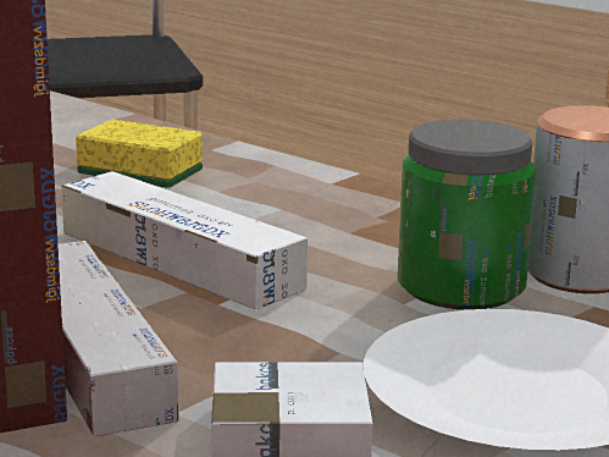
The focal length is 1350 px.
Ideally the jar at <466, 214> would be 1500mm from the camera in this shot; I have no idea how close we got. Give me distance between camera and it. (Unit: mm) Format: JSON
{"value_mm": 833}
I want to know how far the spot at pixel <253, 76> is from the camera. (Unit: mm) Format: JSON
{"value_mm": 4597}
